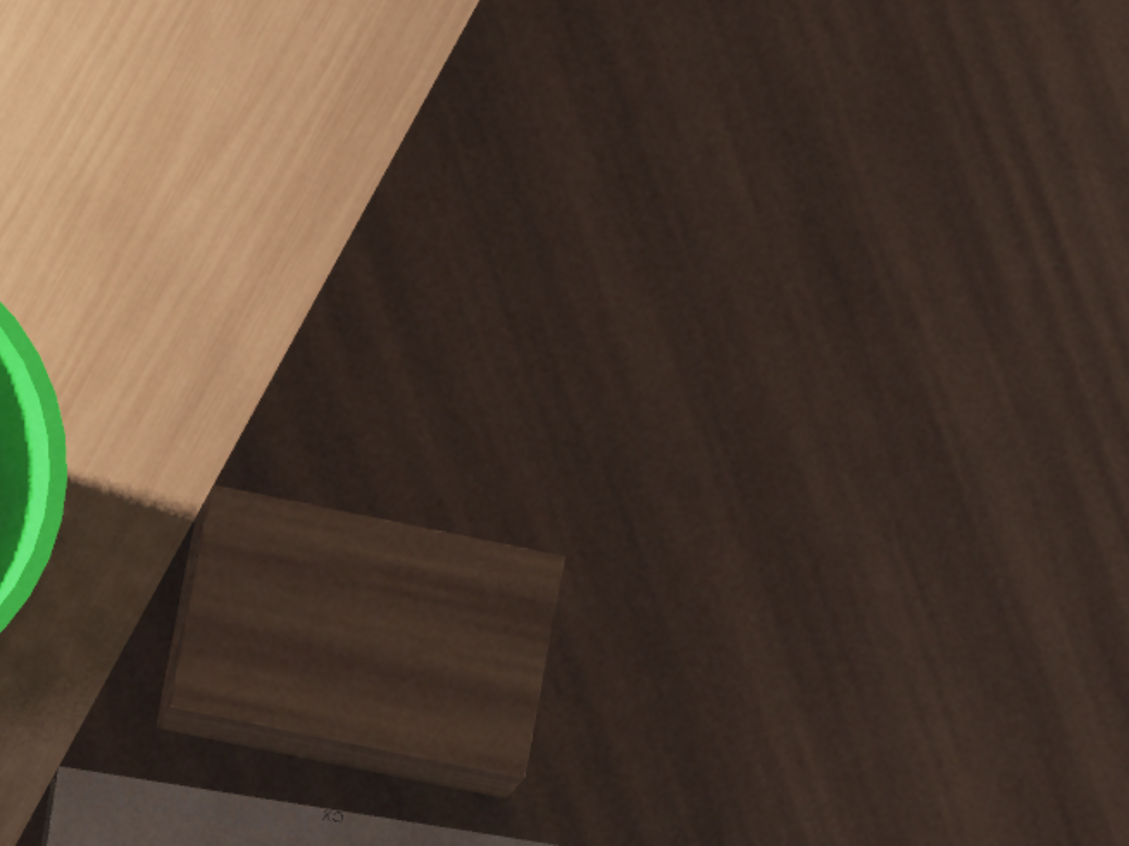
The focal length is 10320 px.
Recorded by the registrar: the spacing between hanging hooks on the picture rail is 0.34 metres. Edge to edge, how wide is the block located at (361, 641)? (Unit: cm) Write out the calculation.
Depth ≈ 224.7 cm
Edges: (336, 764), (385, 521)
Apparent size = √((385 − 336)² + (764 − 521)²) = 248 px
Real size = depth × apparent size / focal length = 224.7 × 248 / 10320 = 5.4 cm
